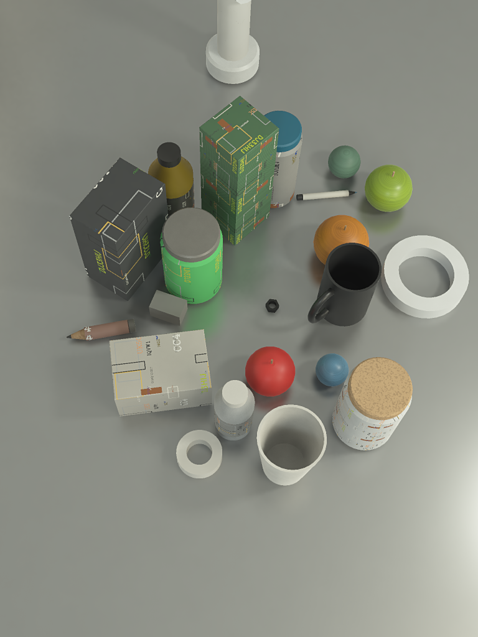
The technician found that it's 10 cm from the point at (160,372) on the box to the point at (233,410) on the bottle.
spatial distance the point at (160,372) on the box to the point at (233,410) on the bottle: 10 cm
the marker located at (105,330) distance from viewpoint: 103 cm
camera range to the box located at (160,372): 96 cm
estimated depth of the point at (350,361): 104 cm
